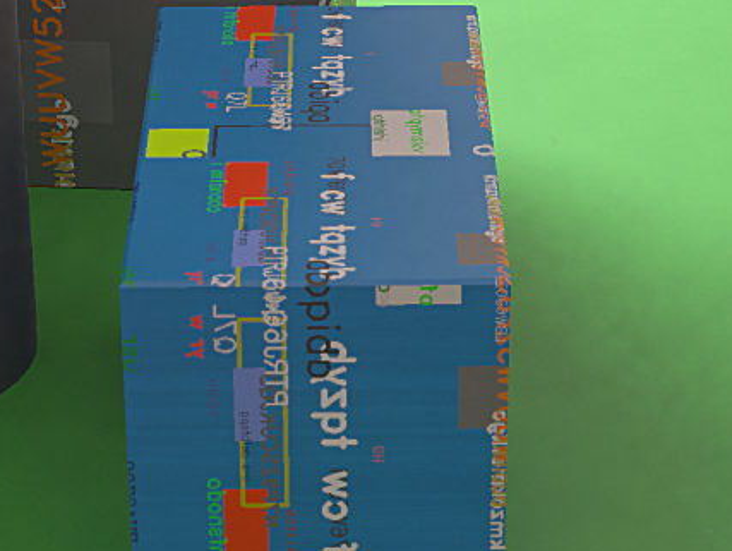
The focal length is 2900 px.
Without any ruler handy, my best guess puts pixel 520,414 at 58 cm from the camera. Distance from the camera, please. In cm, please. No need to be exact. Pixel 520,414 is at a depth of 57 cm.
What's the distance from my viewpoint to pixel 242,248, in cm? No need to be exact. The camera sees pixel 242,248 at a depth of 48 cm.
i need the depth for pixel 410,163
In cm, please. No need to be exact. The depth of pixel 410,163 is 51 cm.
